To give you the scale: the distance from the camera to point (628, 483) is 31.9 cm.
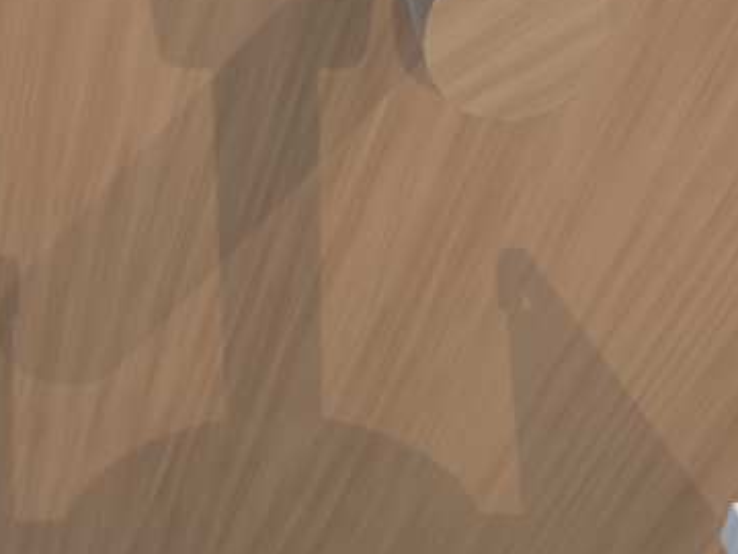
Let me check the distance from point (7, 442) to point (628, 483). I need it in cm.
Approximately 17.3 cm.
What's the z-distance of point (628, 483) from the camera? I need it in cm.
31.9 cm.
